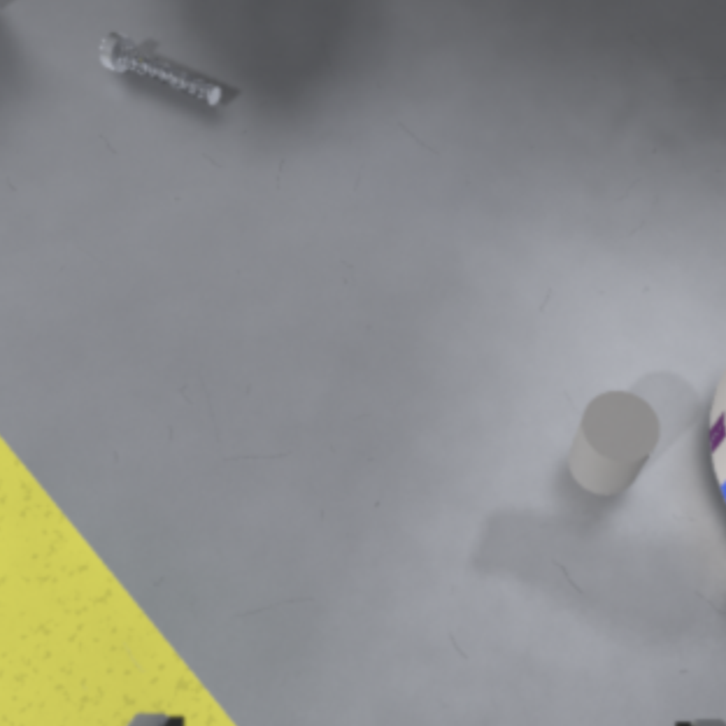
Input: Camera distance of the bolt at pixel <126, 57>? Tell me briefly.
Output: Roughly 279 millimetres.
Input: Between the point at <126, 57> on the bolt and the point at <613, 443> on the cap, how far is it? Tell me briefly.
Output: Estimated: 195 millimetres.
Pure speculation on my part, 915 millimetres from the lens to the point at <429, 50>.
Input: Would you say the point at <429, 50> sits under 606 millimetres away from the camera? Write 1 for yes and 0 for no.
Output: 1
